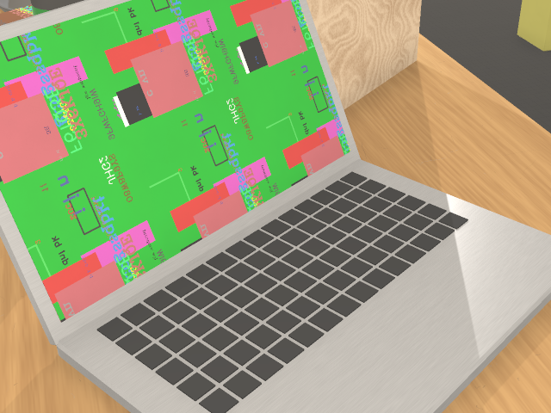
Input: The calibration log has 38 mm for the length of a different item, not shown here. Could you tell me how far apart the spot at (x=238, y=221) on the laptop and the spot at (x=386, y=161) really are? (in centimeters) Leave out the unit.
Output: 17.6
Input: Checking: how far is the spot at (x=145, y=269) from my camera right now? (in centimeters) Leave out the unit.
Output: 54.4
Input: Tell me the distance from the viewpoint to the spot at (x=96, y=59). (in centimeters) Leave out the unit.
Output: 52.8
